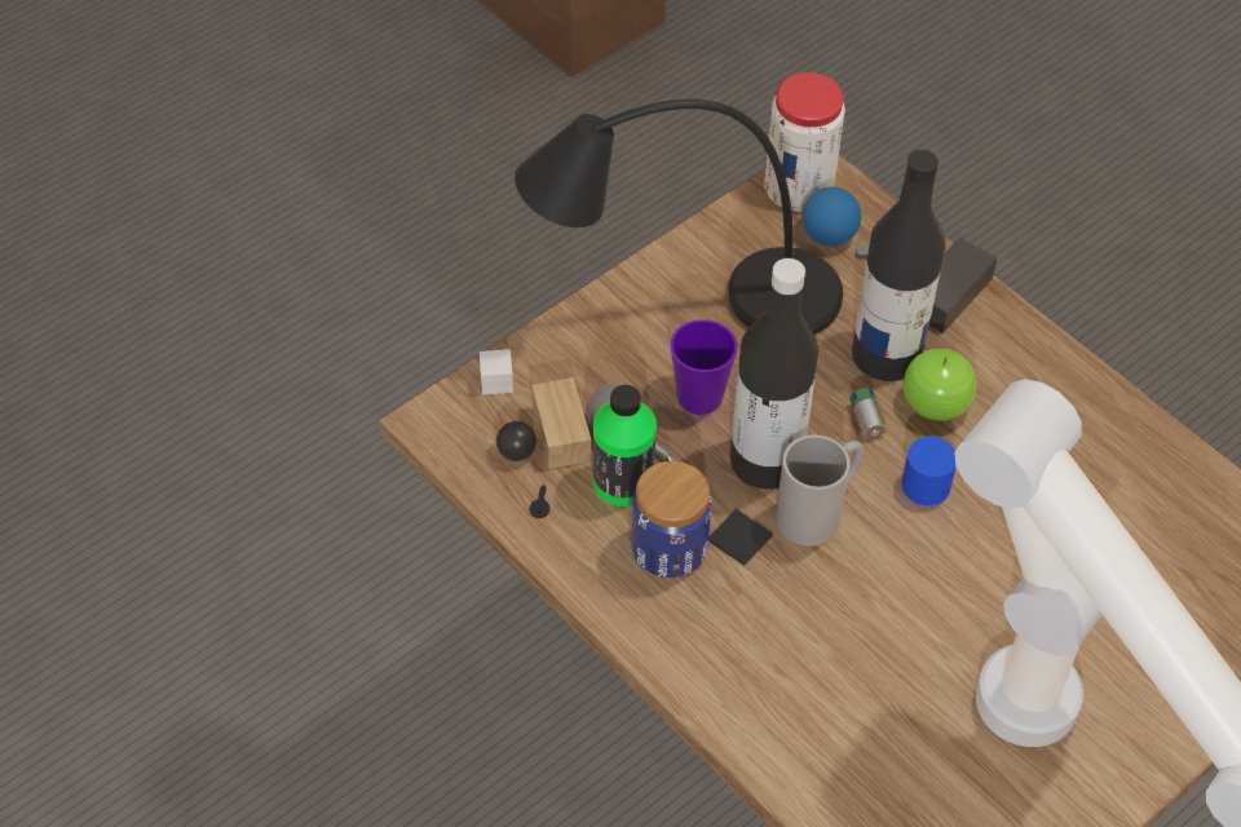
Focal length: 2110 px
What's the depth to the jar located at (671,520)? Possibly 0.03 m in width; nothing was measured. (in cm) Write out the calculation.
Actual size ≈ 7.5 cm
Edges: (632, 518), (709, 520)
Size in pixels = sqrt((709 - 632)^2 + (520 - 518)^2) = 77 px
Depth = focal length * actual size / size in pixels = 2110 * 7.5 / 77 = 205.5 cm
